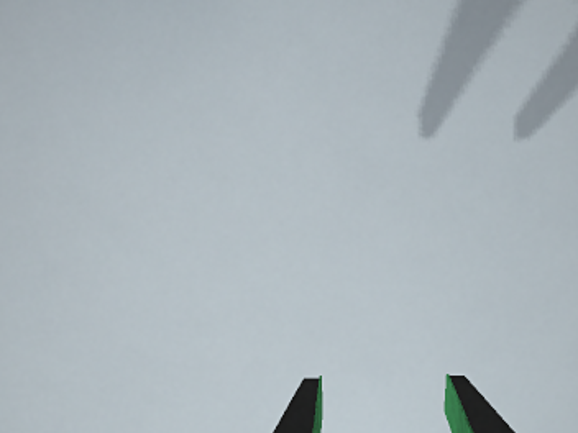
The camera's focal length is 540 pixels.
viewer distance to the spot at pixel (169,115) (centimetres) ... 24.8
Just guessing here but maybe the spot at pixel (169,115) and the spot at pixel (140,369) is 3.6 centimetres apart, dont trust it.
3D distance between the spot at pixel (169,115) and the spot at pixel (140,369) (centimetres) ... 16.2
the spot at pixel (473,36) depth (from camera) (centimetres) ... 22.2
